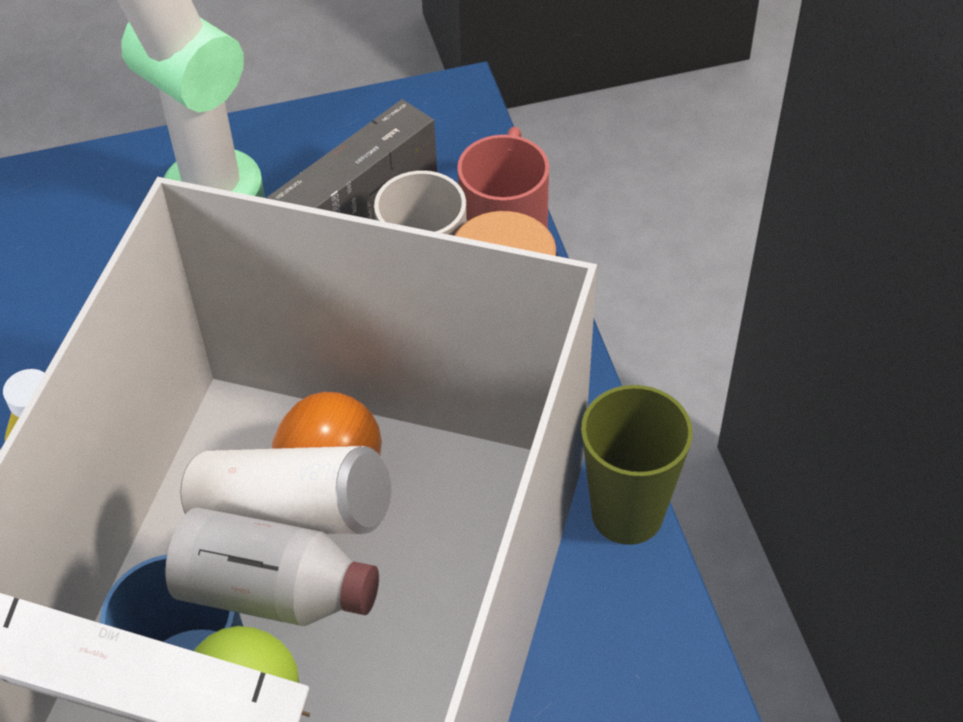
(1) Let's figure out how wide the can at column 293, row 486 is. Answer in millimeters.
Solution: 47 millimeters
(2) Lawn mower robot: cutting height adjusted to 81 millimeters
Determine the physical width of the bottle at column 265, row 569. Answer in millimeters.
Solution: 57 millimeters
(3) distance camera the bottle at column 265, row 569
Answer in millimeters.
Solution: 882 millimeters
